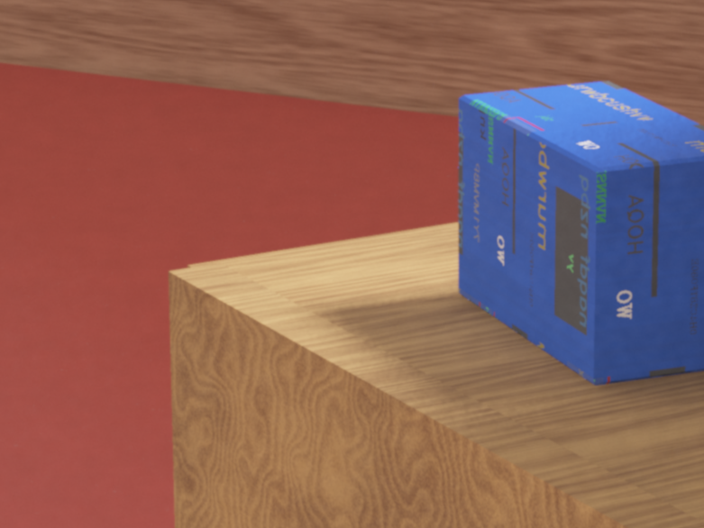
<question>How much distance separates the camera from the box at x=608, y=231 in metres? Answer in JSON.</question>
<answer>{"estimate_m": 0.625}</answer>
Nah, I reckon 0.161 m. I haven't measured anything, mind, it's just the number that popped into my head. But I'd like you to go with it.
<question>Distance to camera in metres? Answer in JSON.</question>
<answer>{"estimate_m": 0.625}</answer>
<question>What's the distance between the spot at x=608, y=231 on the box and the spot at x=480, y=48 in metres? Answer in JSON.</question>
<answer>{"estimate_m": 4.366}</answer>
